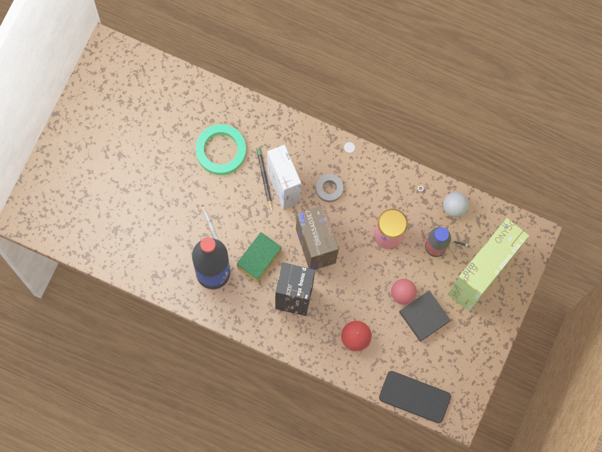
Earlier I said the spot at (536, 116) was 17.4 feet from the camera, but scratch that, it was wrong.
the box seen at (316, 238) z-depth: 11.1 feet
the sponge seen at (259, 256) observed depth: 11.4 feet
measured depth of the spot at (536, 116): 14.6 feet
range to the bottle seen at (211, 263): 10.8 feet
